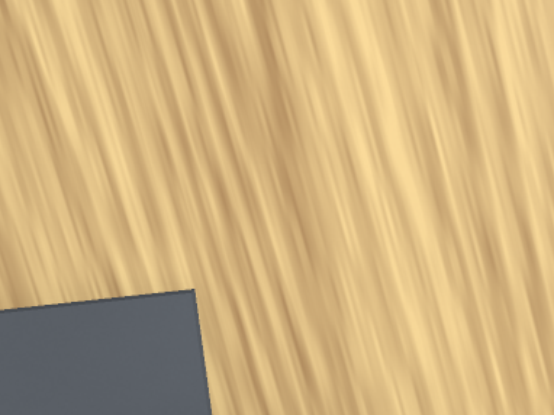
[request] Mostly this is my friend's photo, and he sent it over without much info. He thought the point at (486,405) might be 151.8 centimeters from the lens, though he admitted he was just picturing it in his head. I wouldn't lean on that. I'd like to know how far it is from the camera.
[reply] Around 15.3 centimeters.
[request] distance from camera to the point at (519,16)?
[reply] Around 14.5 centimeters.
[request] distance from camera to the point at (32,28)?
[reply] Around 15.1 centimeters.
